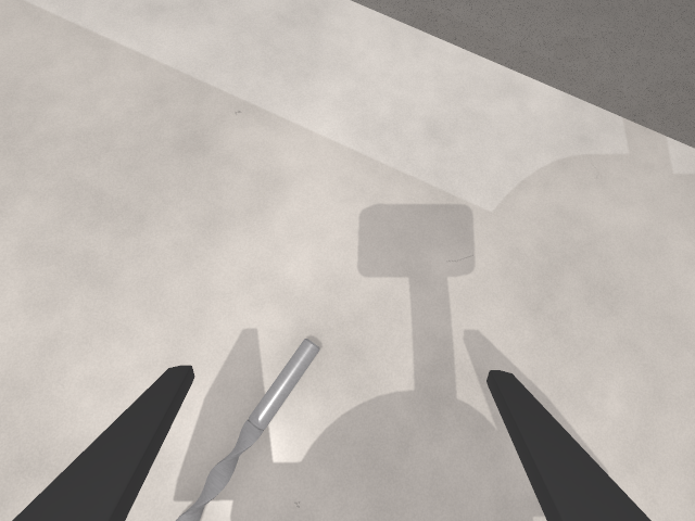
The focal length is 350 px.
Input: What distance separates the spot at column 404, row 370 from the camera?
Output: Estimated at 14.8 centimetres.
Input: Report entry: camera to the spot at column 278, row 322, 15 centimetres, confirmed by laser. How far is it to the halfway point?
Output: It works out to 7.5 centimetres.
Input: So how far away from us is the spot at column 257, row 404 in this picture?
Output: Depth: 14.1 centimetres.
